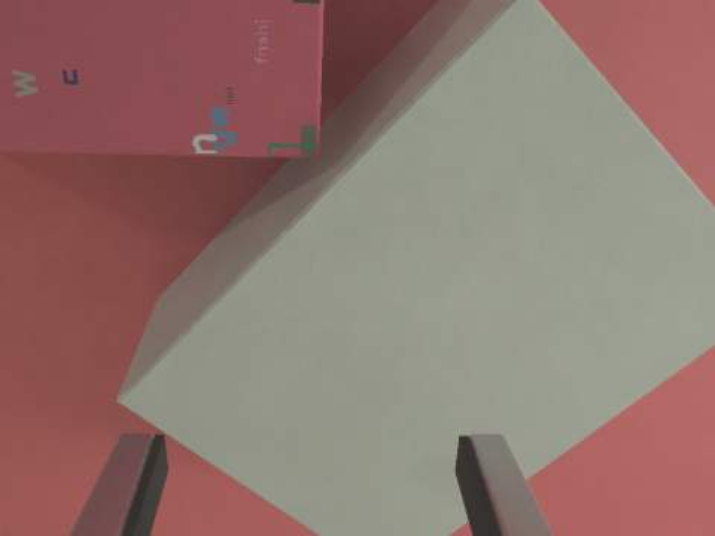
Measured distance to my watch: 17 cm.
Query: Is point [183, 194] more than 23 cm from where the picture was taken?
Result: no
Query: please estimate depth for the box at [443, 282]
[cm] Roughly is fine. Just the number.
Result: 16
